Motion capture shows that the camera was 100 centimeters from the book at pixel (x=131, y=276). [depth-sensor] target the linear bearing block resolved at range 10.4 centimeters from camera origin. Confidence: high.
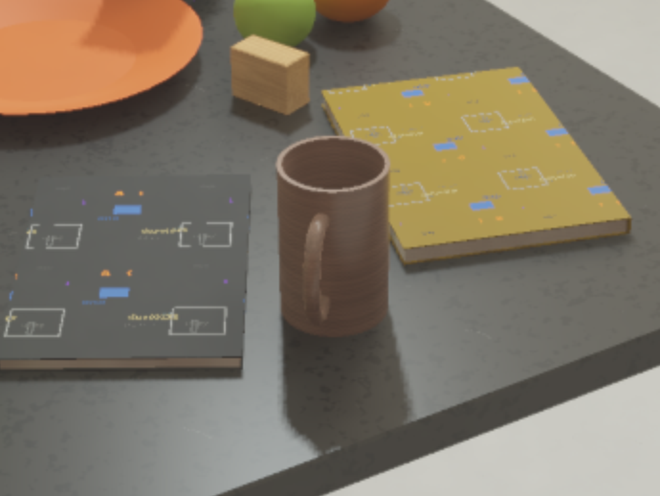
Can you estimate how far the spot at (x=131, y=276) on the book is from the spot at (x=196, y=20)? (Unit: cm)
Around 31.2 centimeters
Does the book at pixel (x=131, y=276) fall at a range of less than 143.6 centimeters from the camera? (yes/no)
Yes
